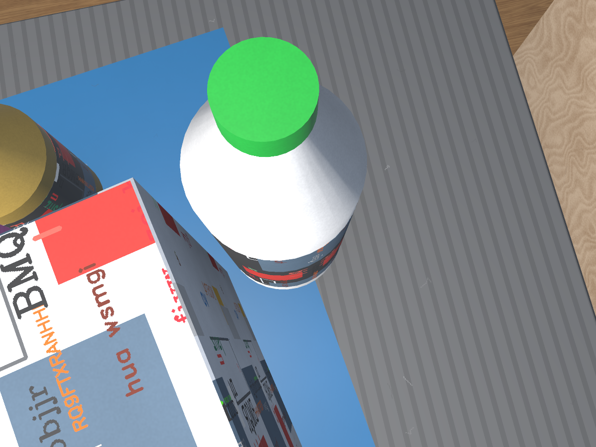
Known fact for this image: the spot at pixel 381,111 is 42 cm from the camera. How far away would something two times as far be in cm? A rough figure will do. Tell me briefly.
That would be 84 cm.
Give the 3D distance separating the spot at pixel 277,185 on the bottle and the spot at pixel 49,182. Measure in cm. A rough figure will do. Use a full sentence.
From the spot at pixel 277,185 on the bottle to the spot at pixel 49,182 it is 17 cm.
